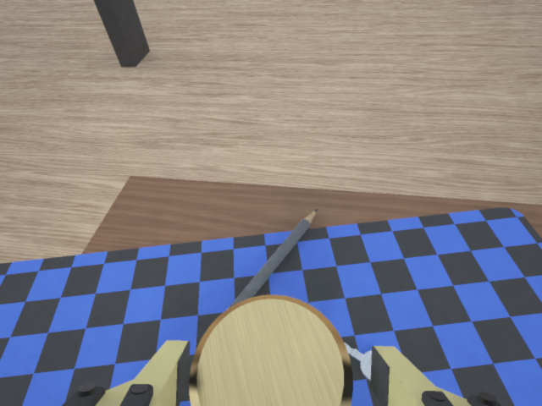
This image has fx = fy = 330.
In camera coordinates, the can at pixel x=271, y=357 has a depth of 13.2 cm.
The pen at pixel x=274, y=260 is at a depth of 29.1 cm.
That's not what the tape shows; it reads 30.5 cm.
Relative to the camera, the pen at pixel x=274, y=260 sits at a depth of 30.5 cm.
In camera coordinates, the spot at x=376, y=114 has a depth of 179.2 cm.
